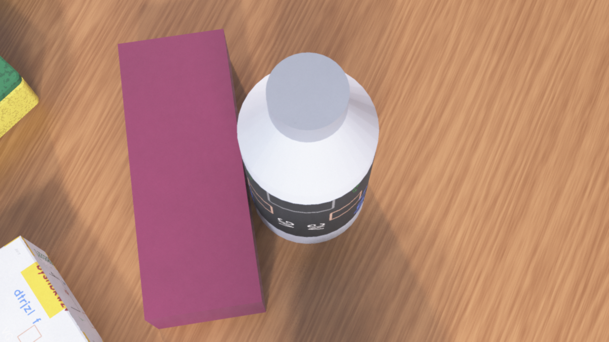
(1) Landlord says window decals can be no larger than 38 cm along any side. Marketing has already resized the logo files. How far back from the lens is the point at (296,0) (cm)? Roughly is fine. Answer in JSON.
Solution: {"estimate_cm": 44}
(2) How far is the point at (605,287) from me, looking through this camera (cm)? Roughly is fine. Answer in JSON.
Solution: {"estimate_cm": 39}
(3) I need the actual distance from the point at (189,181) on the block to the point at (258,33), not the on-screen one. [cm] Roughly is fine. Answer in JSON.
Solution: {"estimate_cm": 10}
